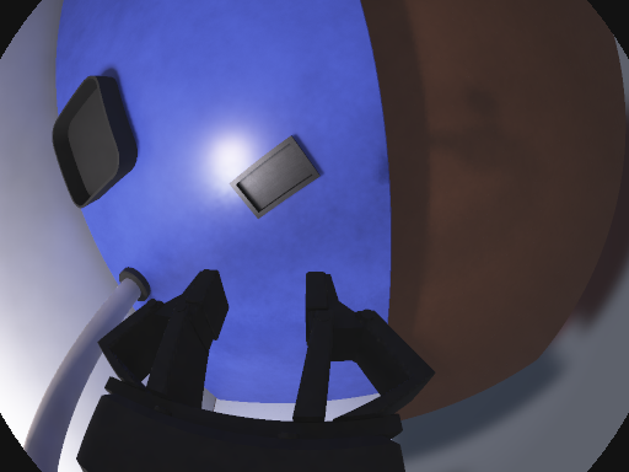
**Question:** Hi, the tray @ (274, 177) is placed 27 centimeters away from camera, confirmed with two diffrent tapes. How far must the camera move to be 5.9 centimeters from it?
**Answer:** 21.1 centimeters.

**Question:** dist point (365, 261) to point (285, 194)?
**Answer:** About 15.6 centimeters.

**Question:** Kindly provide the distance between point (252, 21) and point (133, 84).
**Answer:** About 19 centimeters.

